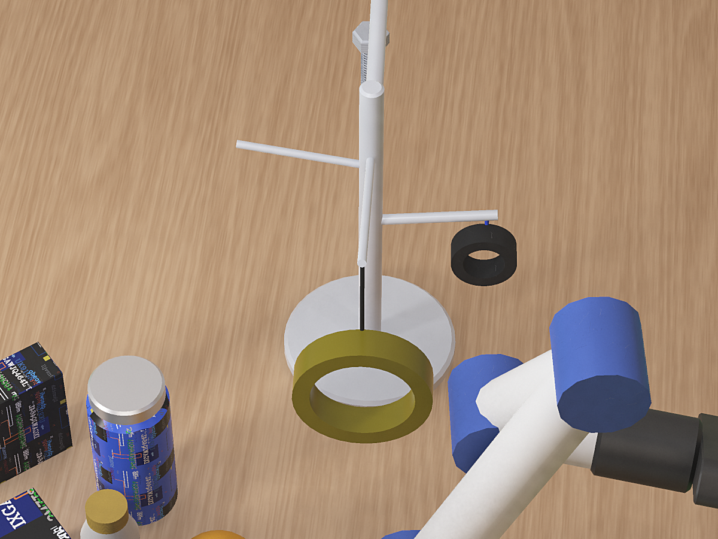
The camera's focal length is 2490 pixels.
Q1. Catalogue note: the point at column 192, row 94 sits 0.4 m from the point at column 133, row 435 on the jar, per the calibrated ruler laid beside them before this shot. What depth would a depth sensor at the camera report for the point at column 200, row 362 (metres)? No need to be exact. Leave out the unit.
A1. 1.7

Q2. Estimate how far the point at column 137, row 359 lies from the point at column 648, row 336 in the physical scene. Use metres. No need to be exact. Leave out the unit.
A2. 0.4

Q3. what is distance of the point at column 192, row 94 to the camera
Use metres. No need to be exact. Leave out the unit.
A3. 1.8

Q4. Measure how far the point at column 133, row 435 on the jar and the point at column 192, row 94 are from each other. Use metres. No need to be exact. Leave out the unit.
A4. 0.4

